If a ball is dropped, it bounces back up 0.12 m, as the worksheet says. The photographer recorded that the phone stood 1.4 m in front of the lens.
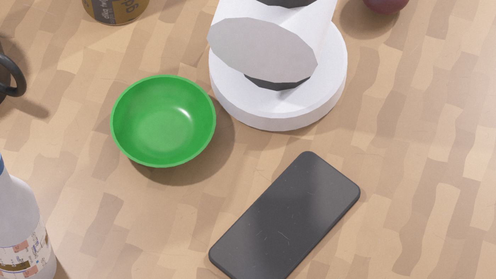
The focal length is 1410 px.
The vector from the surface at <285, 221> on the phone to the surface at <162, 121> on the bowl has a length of 0.17 m.
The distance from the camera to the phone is 1.4 m.
